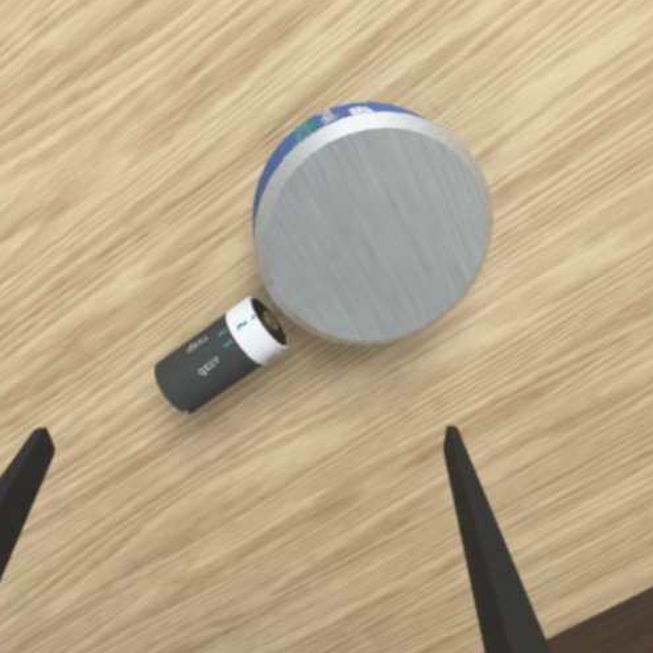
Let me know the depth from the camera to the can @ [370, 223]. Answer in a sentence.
The camera is separated from the can @ [370, 223] by 7.7 inches.
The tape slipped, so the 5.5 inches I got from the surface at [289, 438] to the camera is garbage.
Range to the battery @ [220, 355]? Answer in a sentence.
The camera is separated from the battery @ [220, 355] by 8.8 inches.
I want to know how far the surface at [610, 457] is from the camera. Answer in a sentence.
The surface at [610, 457] has a depth from the camera of 12.2 inches.
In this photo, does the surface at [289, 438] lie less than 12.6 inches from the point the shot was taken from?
Yes.
